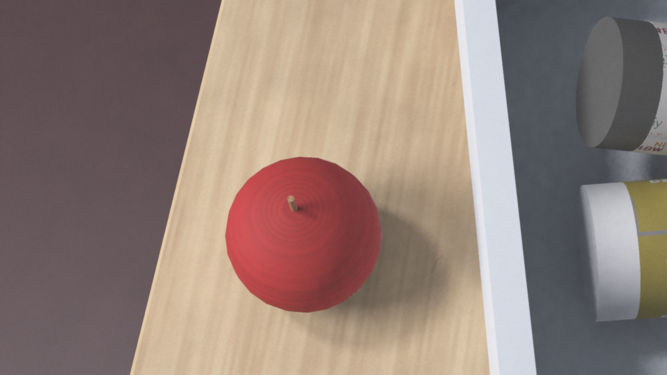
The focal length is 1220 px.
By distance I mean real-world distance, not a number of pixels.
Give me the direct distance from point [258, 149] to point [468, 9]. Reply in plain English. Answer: Estimated: 12.1 centimeters.
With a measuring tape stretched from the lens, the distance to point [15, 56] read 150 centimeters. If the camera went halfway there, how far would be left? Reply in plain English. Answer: Going by the figure you gave, it's 75 centimeters.
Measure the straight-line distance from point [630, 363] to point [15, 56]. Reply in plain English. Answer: It comes to 115.6 centimeters.
